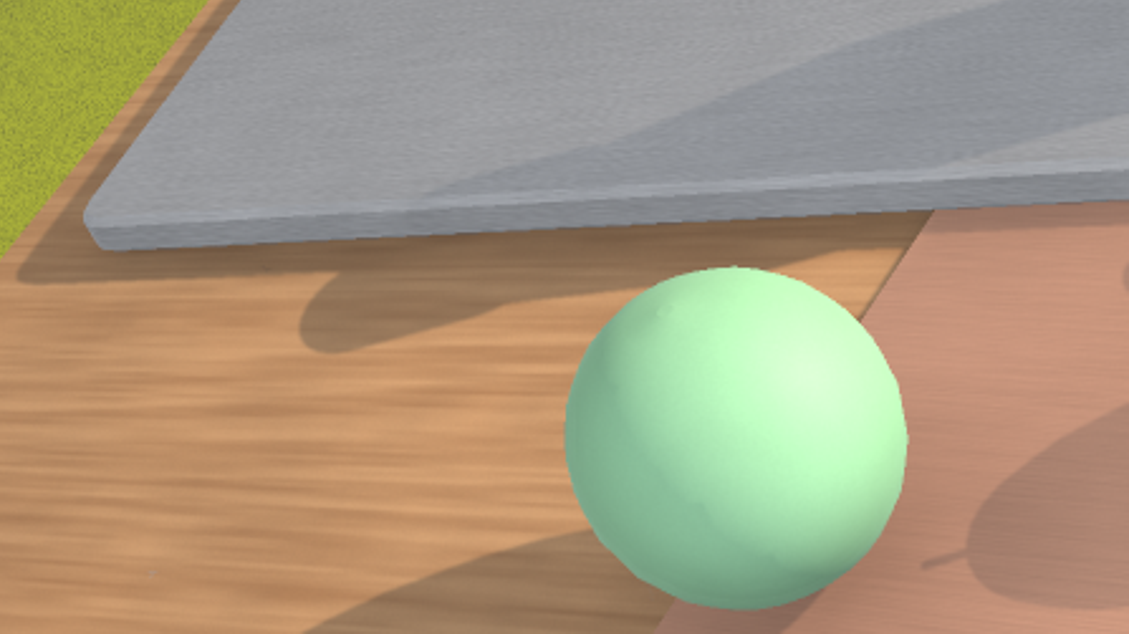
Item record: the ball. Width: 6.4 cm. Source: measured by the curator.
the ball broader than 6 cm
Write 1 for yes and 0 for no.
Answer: 1
